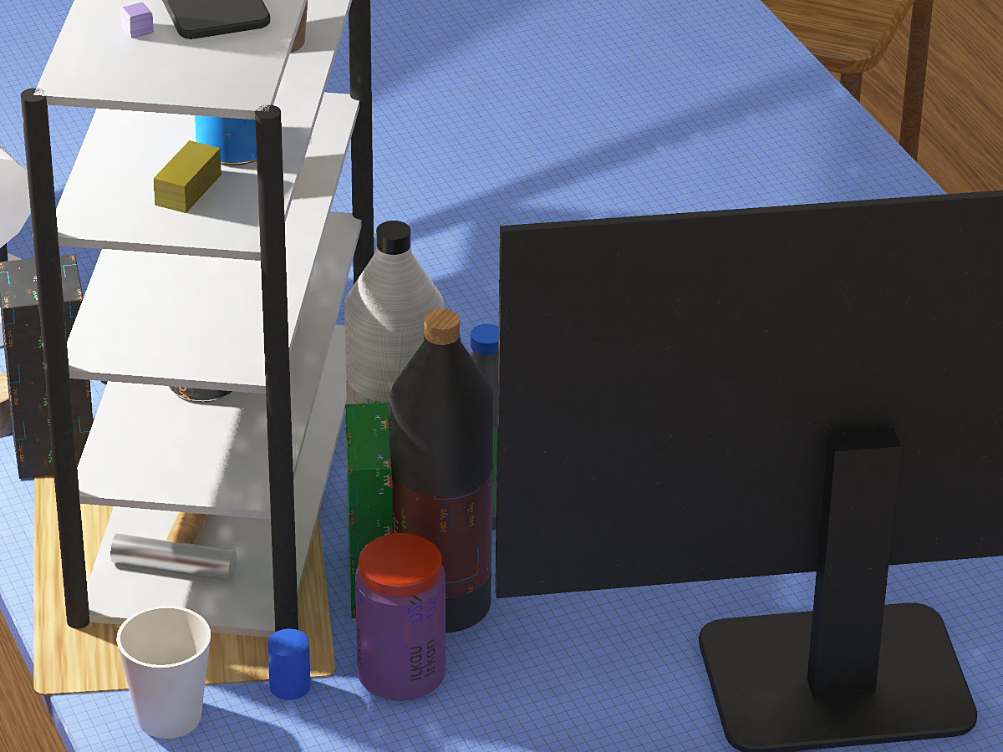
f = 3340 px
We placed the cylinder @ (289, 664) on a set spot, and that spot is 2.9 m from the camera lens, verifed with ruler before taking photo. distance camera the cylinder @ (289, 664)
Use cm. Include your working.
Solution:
Depth: about 290.0 cm (given)
So the depth is 290.0 cm.
